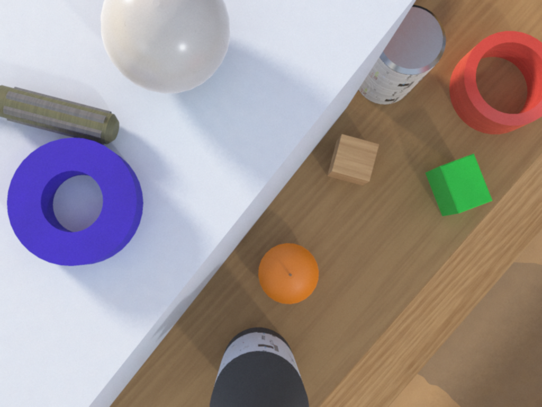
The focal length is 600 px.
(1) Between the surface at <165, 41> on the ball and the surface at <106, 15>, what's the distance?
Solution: 3.4 centimeters.
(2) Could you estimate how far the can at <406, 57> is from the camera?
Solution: 54.6 centimeters.
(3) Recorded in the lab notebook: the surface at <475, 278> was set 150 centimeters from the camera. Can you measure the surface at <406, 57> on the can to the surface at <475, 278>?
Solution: 108.6 centimeters.
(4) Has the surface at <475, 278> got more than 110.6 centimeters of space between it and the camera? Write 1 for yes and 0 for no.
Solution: 1
